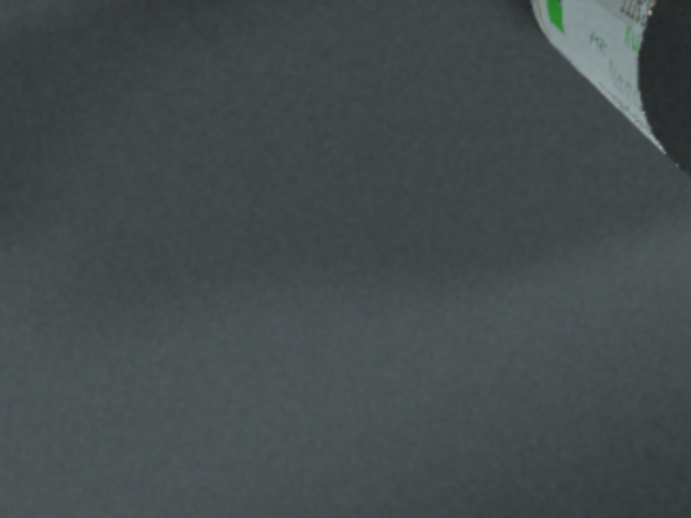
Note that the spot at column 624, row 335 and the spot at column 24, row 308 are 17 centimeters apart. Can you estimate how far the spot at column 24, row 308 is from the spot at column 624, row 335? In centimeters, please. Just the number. 17
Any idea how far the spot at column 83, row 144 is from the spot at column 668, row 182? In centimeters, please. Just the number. 15.8
